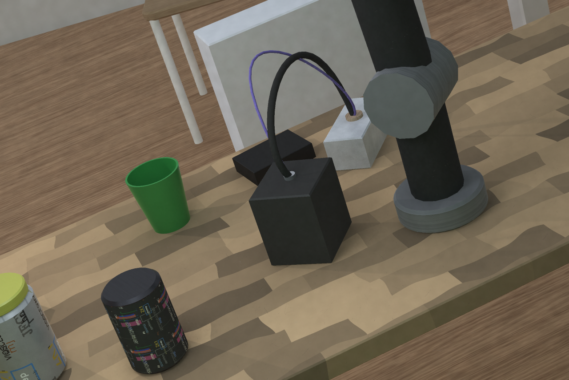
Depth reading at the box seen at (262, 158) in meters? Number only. 1.71
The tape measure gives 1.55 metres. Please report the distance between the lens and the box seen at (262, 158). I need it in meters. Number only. 1.55
